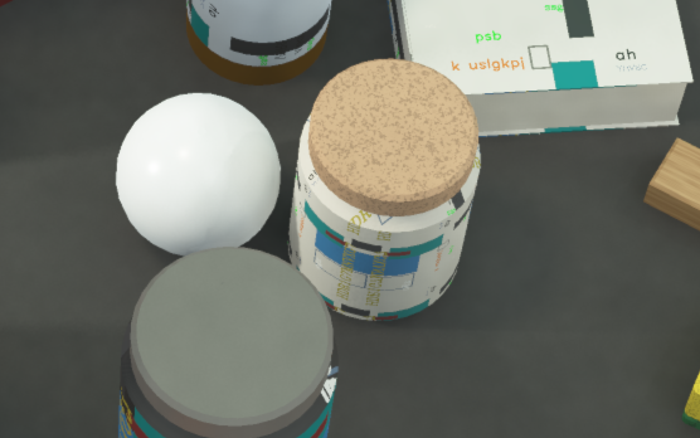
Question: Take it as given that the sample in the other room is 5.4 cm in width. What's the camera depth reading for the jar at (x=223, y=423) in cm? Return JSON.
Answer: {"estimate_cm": 98.8}

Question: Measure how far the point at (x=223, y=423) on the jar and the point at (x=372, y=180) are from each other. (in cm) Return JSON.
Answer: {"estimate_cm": 15.3}

